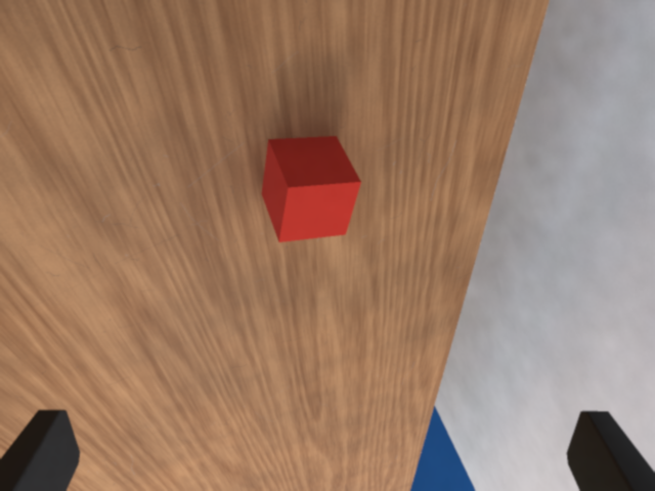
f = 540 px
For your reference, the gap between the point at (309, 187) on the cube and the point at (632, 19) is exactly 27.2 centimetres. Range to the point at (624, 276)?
About 44.4 centimetres
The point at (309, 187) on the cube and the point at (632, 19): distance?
27.2 centimetres
